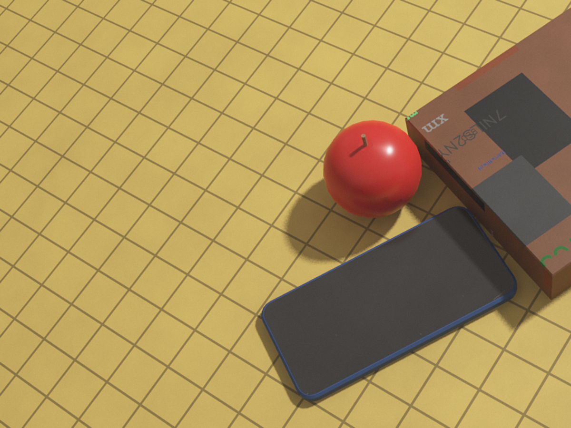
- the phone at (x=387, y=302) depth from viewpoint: 0.596 m
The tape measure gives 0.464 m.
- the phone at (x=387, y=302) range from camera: 0.464 m
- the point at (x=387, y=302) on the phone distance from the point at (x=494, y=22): 0.177 m
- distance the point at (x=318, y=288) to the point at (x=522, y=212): 0.103 m
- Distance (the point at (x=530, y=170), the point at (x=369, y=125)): 0.079 m
